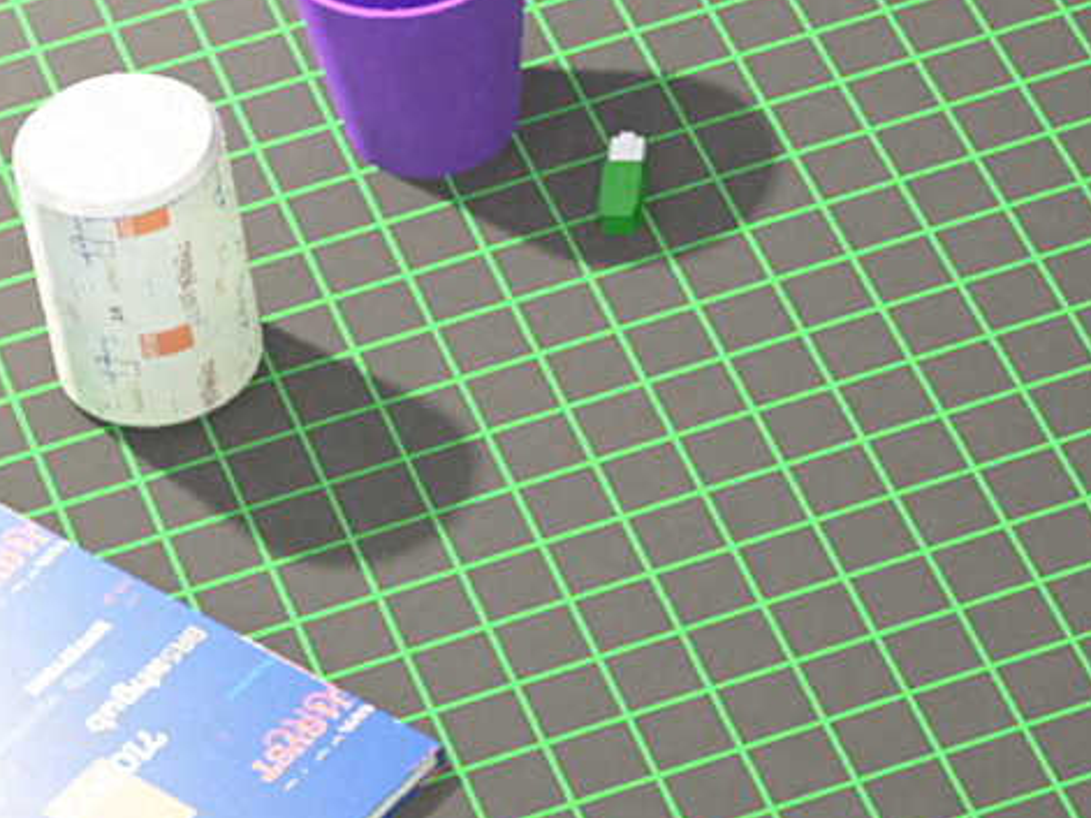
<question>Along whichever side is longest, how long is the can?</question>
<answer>Somewhere around 0.4 feet.</answer>
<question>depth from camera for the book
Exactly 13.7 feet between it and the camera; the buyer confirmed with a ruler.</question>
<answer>13.7 feet, as you mentioned.</answer>
